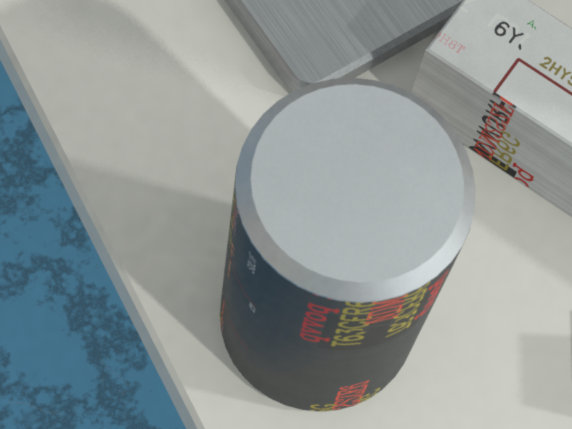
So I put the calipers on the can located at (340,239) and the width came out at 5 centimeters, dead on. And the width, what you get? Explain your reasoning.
Real size ≈ 5.0 cm (given)
No estimate is needed, so the answer is 5.0 cm.
